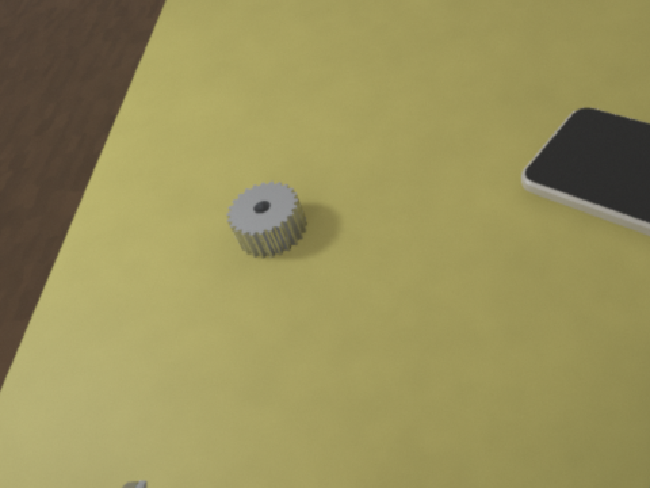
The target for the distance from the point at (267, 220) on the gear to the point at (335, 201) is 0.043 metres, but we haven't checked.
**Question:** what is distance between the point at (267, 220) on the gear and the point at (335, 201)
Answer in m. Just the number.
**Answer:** 0.049

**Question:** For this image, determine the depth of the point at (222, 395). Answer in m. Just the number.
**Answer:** 0.317

